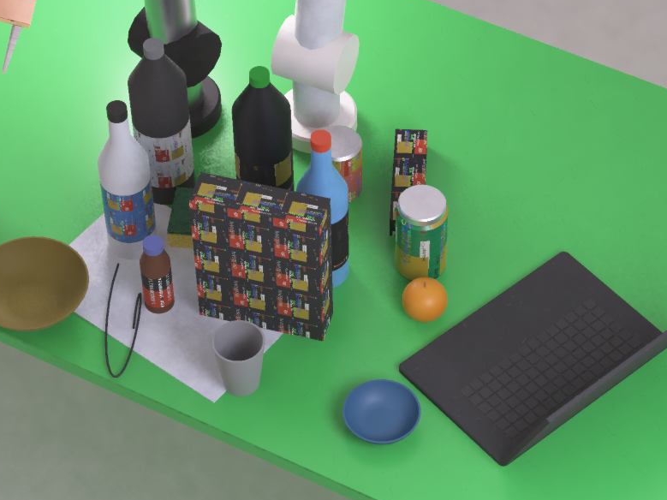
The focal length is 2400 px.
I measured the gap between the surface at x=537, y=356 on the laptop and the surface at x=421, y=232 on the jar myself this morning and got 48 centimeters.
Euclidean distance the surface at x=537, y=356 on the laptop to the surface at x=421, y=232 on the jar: 48 centimeters
